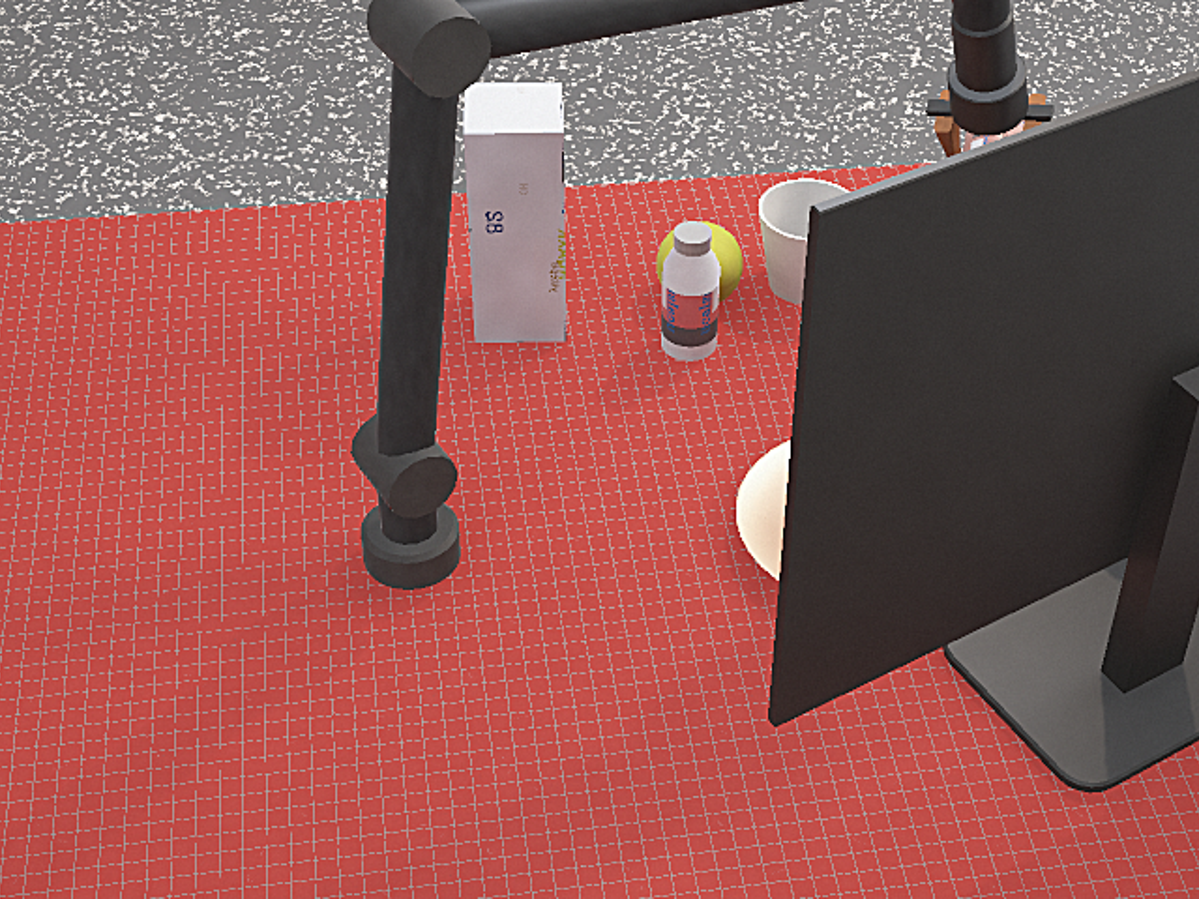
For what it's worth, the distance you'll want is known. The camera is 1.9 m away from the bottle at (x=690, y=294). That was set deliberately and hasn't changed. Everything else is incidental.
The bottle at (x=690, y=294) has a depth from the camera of 1.9 m.
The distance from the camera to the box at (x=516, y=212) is 1.86 m.
